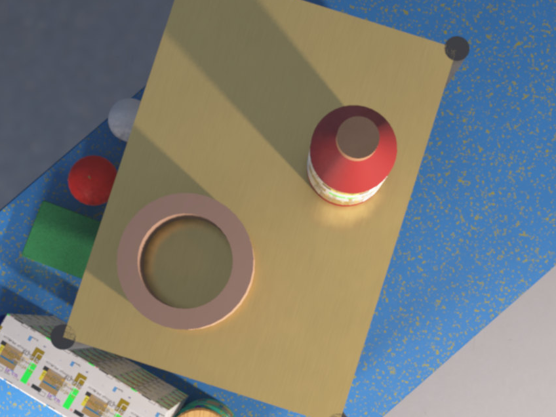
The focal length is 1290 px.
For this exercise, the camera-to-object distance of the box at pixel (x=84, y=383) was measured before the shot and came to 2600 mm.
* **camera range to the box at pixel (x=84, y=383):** 2600 mm
